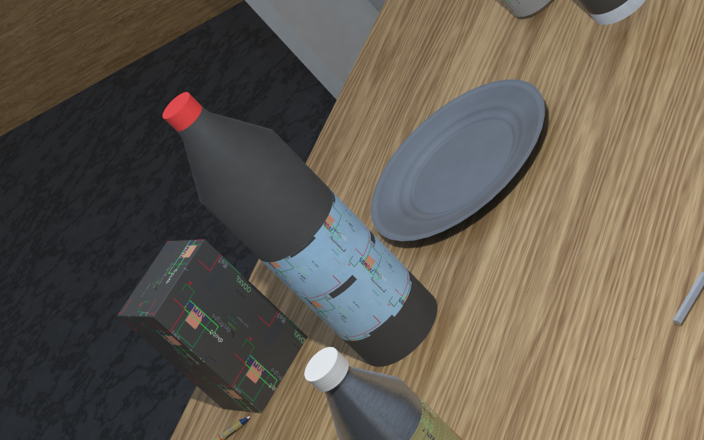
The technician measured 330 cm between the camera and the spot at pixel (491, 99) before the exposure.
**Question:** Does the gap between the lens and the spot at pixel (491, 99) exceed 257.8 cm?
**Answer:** yes

